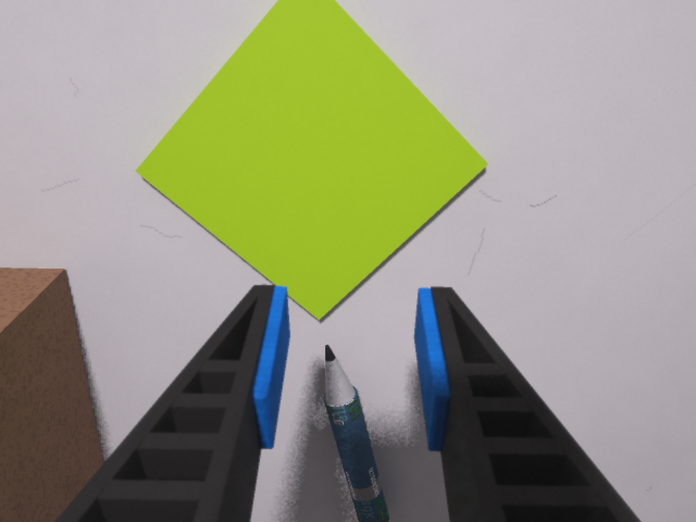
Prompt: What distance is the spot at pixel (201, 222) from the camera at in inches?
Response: 6.4 in

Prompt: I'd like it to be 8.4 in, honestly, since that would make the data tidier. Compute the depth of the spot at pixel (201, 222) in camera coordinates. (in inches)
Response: 6.4 in

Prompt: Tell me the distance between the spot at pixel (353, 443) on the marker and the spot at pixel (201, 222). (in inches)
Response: 3.6 in

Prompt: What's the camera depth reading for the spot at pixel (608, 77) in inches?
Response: 6.1 in

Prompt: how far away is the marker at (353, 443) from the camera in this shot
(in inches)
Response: 7.5 in

